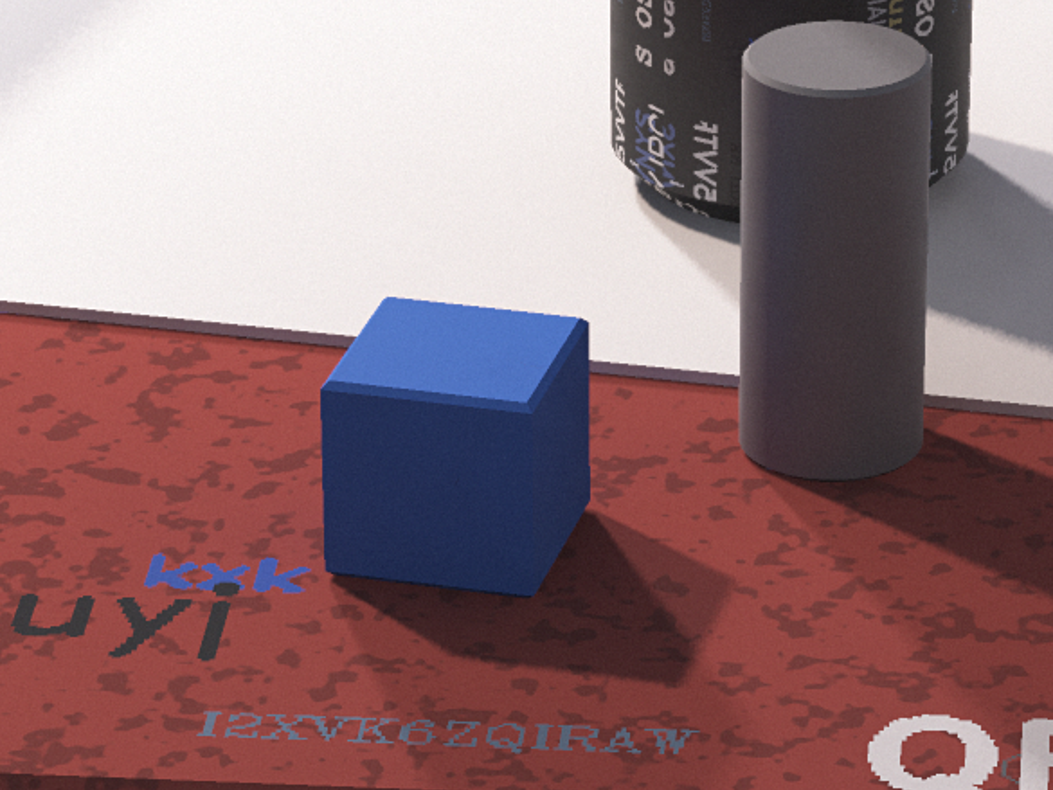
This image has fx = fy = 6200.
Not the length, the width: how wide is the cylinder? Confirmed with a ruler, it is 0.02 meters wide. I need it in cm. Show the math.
True size = 2.0 cm (your figure)
Answer: 2.0 cm
